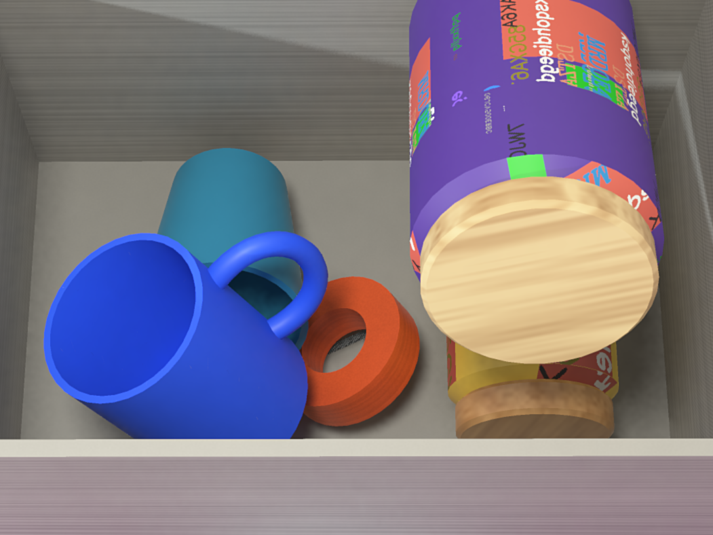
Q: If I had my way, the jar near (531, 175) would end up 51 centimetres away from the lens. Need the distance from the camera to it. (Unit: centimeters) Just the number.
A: 61.1
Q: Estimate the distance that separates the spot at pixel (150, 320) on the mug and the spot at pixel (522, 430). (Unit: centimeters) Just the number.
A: 16.2
